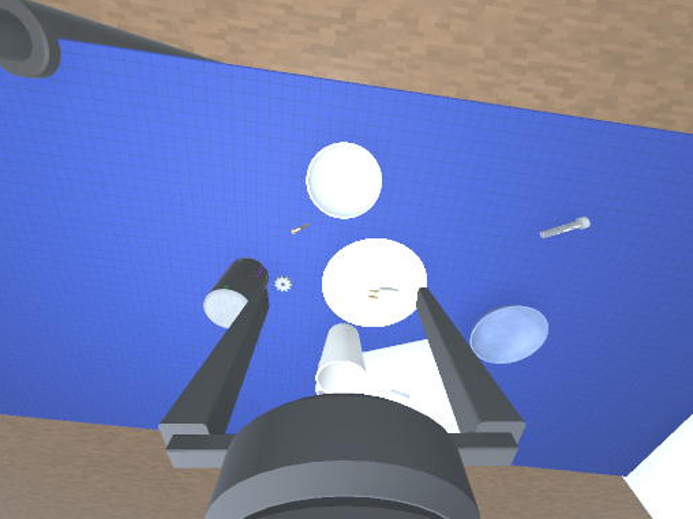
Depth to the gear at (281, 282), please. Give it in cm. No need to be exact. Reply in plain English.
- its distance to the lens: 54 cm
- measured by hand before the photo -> That's 54 cm.
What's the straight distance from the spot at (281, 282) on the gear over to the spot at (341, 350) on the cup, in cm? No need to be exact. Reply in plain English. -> 16 cm
